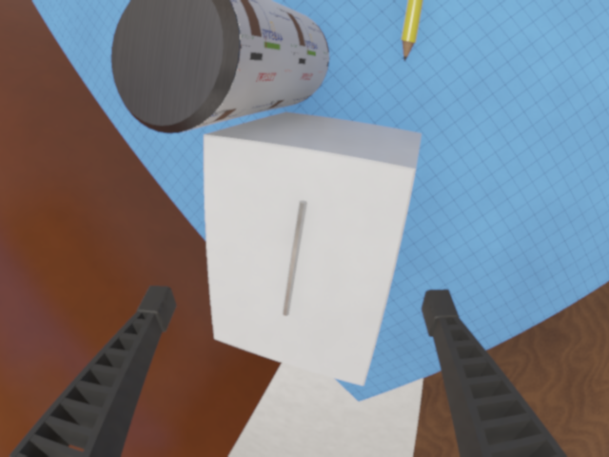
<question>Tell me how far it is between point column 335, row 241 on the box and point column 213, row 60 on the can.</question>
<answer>About 8.6 cm apart.</answer>
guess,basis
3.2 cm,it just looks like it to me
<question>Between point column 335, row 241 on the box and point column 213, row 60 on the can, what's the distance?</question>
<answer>~8.6 cm</answer>
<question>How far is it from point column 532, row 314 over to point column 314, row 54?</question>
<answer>24 cm</answer>
